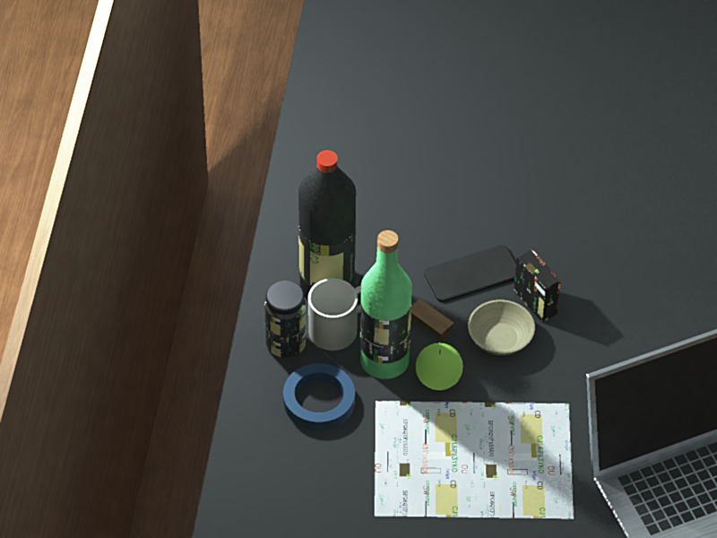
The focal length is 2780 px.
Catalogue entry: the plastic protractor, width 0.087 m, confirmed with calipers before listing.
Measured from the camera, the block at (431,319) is 4.36 m away.
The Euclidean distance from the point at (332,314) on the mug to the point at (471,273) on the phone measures 0.23 m.
